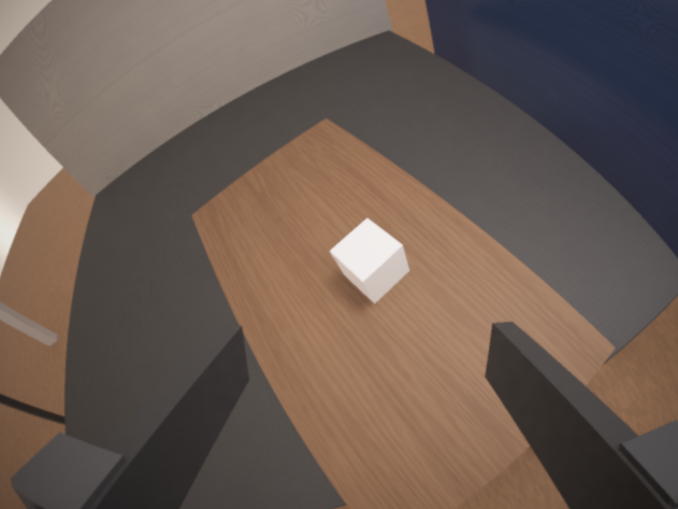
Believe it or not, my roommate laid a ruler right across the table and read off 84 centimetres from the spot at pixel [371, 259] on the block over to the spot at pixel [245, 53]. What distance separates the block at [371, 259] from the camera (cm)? It's 41.6 centimetres away.
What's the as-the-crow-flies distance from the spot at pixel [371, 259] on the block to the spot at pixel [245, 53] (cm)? According to the information above, 84 centimetres.
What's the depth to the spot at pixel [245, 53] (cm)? It's 87.9 centimetres away.
